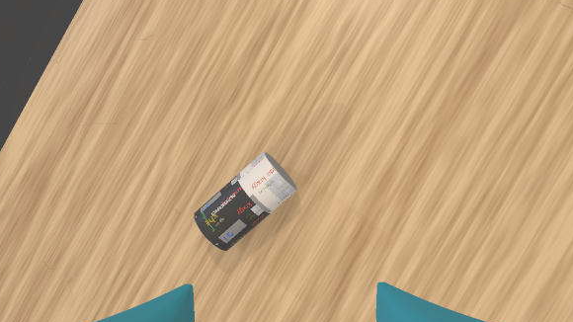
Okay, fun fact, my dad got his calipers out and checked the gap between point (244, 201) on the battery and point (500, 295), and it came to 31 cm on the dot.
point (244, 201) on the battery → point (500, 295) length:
31 cm
